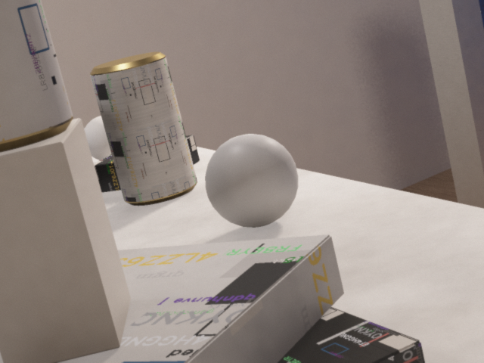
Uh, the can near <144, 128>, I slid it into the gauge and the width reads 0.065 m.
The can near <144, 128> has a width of 0.065 m.
